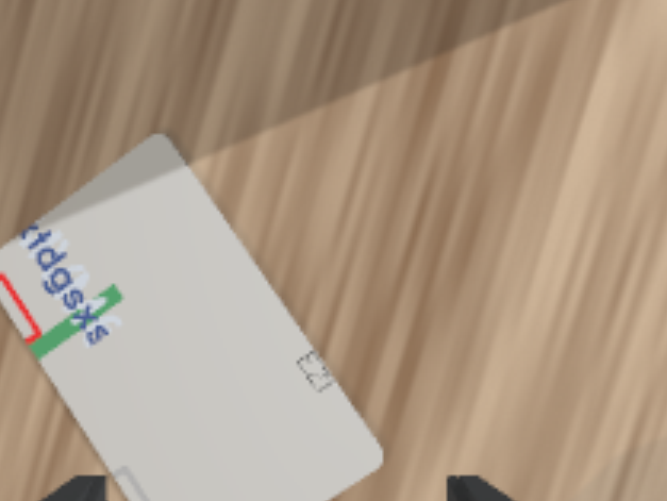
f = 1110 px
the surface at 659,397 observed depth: 0.23m
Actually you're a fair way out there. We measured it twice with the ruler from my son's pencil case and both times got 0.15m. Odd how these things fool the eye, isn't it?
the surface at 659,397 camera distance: 0.15m
